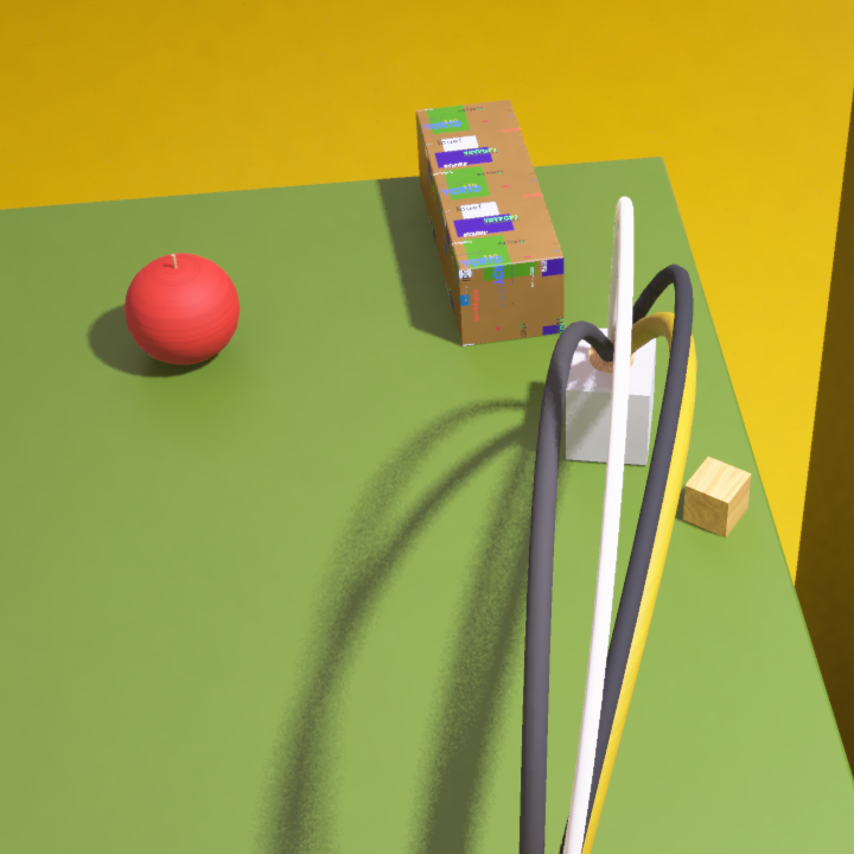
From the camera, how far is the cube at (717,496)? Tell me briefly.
The range from the camera to the cube at (717,496) is 114.6cm.
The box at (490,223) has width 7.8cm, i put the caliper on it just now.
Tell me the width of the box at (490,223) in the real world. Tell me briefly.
The physical width of the box at (490,223) comes out to 7.8cm.
